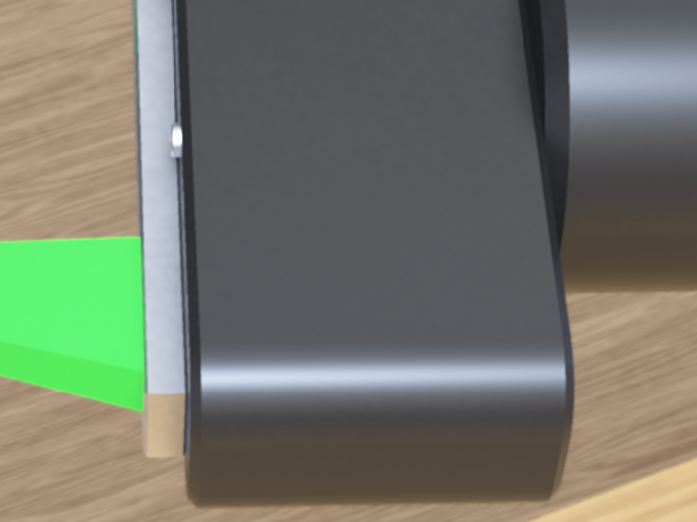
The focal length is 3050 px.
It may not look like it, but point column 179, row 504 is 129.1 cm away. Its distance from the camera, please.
129.1 cm from the camera.
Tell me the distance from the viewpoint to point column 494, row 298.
That's 30.7 cm.
